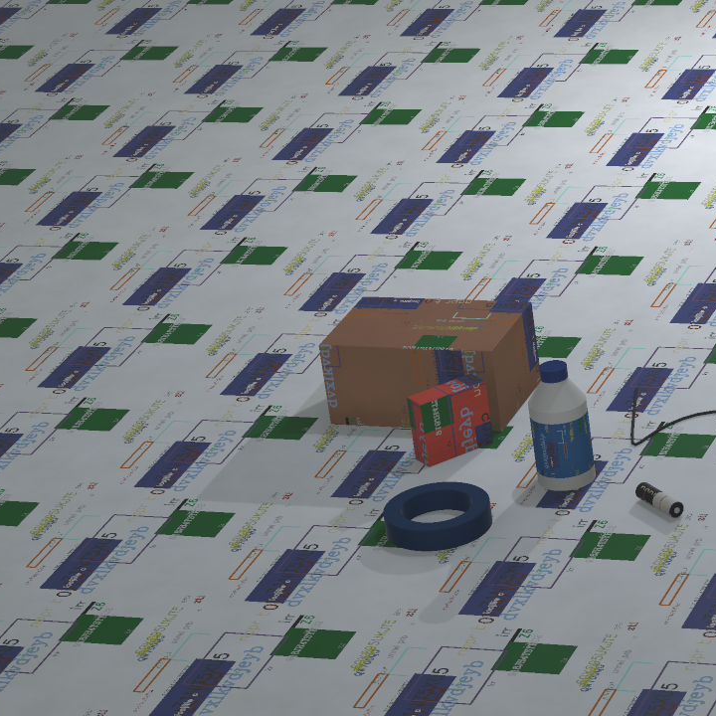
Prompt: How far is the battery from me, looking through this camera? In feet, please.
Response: 13 feet.

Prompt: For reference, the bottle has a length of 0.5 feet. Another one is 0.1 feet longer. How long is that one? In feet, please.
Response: 0.6 feet.

